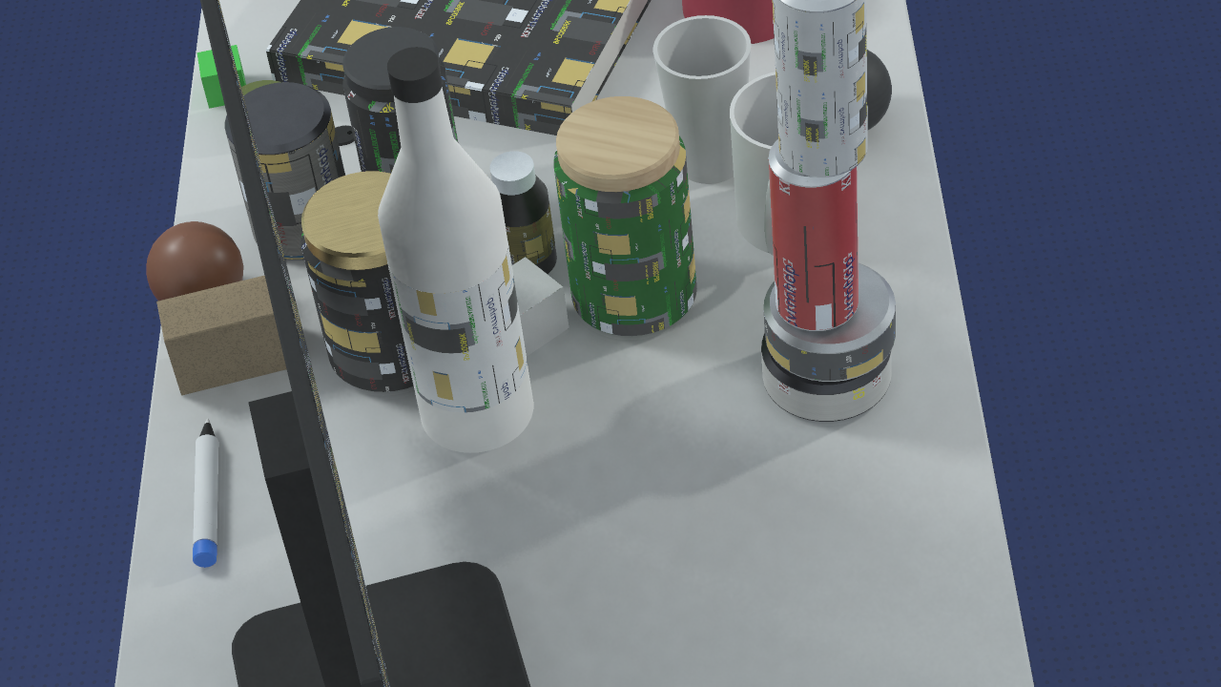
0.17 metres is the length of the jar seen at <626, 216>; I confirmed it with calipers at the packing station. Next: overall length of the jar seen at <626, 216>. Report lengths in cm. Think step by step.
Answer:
Real span = 17.0 cm (as stated)
Answer: 17.0 cm
